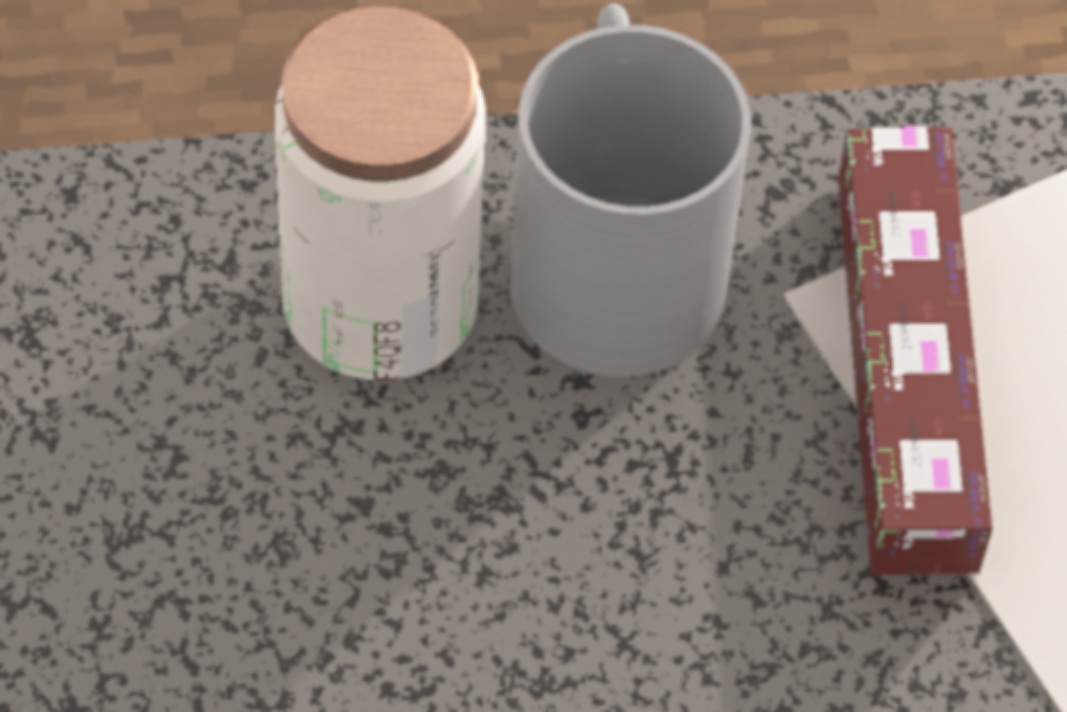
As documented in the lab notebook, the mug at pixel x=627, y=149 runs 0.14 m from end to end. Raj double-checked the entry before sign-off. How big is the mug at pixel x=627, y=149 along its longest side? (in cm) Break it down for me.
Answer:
Actual span = 14.0 cm (from the question)
So the length is 14.0 cm.
